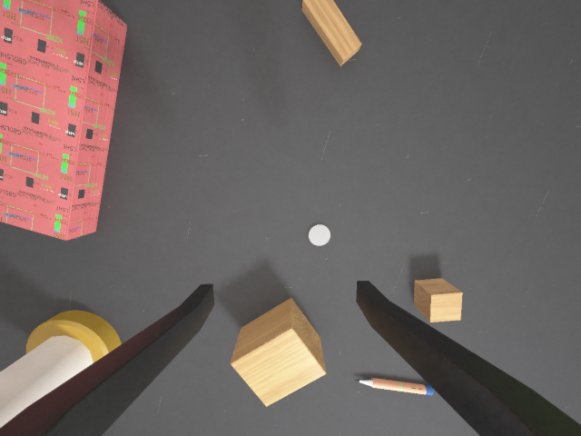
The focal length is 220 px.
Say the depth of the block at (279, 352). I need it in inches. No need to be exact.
8 in.
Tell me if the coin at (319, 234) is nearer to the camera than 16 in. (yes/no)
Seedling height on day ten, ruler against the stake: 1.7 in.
Yes.
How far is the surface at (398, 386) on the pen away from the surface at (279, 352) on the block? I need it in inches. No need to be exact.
7 in.
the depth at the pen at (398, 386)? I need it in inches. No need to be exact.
10 in.
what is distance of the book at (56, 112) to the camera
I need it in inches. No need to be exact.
7 in.
